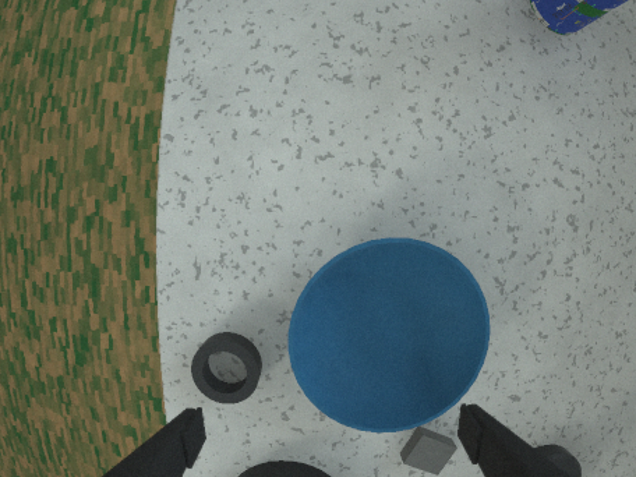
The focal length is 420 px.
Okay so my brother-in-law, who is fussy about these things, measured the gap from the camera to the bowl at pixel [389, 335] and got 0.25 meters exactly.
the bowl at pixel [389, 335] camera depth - 0.25 meters
